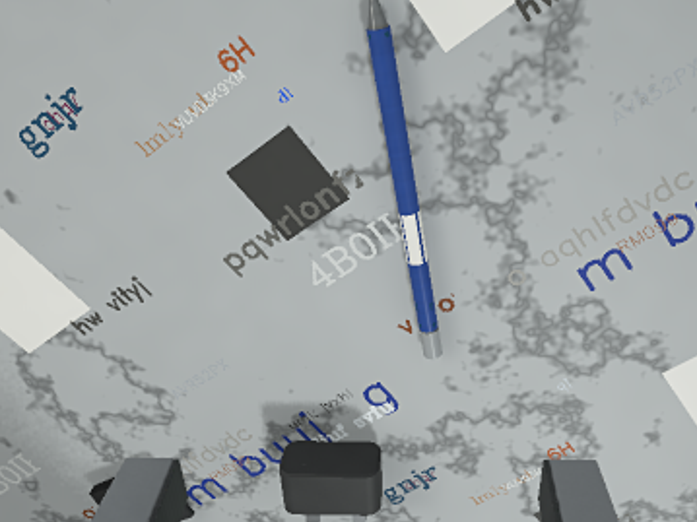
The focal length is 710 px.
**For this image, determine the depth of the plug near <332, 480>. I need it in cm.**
30.6

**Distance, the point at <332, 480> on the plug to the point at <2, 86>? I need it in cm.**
19.7

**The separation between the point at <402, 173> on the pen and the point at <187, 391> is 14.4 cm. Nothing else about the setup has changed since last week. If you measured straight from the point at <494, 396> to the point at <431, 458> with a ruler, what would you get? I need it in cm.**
4.6

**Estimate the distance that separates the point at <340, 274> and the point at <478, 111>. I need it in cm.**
8.4

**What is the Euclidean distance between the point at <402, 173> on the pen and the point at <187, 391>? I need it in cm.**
14.4

